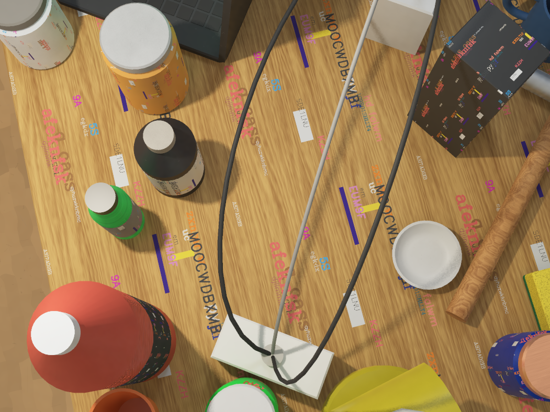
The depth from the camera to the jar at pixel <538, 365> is 69 cm.
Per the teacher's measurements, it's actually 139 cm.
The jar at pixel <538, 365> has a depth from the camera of 139 cm.
